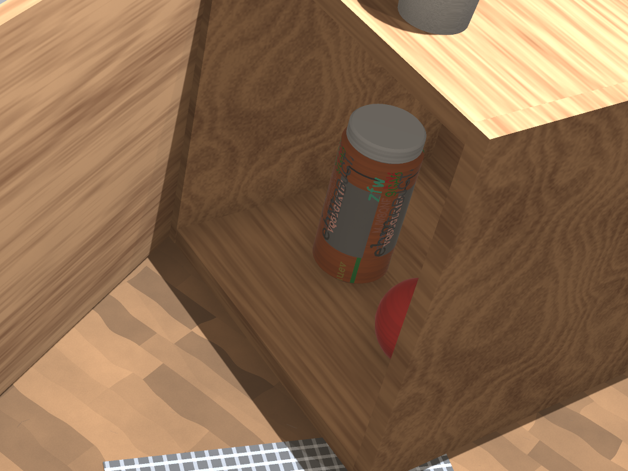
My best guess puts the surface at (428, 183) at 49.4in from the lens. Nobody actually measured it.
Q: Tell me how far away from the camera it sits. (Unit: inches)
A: approximately 46.2in
